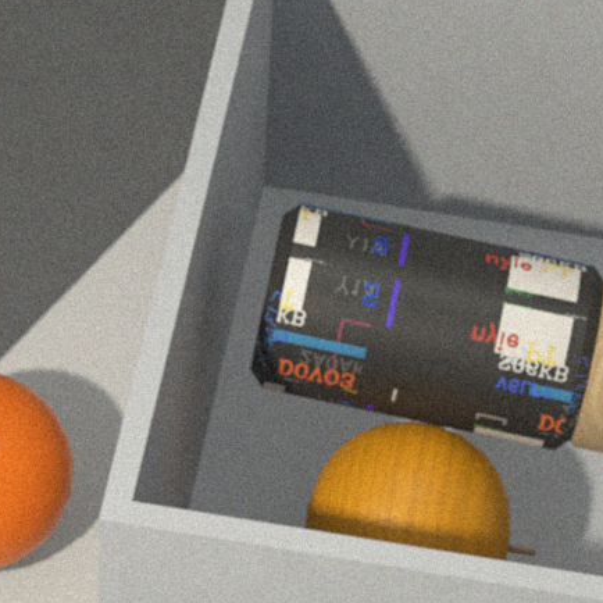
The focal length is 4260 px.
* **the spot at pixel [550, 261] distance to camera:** 1.6 meters
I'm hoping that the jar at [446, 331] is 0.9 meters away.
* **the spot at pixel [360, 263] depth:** 1.5 meters
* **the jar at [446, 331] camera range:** 1.5 meters
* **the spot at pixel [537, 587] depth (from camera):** 1.4 meters
